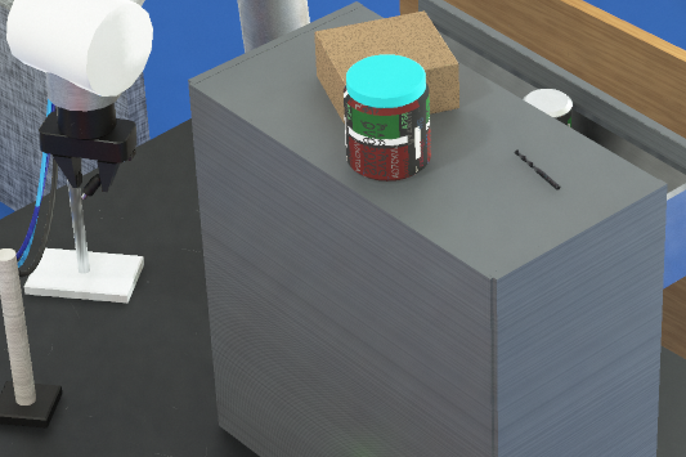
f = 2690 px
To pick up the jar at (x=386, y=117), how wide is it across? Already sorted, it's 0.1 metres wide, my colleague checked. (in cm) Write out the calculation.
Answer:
Physical size ≈ 10.0 cm (as stated)
So the width is 10.0 cm.
